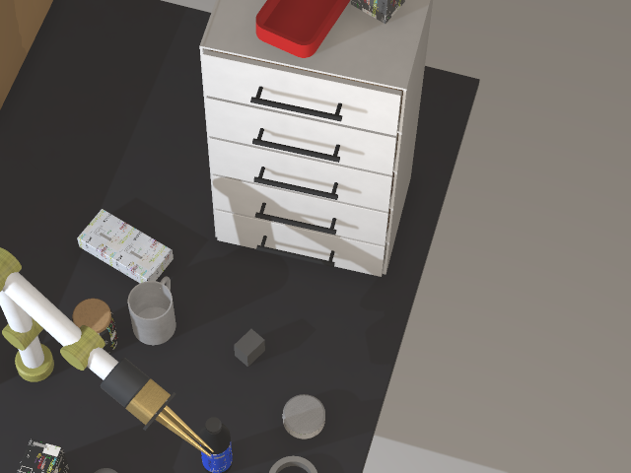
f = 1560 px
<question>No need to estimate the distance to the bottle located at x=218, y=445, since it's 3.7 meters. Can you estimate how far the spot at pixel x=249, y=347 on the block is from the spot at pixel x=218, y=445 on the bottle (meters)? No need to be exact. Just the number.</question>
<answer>0.3</answer>
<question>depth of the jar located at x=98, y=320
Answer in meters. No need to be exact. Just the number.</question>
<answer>3.9</answer>
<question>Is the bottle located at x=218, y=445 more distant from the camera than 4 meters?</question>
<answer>Nope.</answer>
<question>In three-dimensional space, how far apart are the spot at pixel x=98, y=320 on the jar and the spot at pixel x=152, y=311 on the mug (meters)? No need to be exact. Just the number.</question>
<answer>0.2</answer>
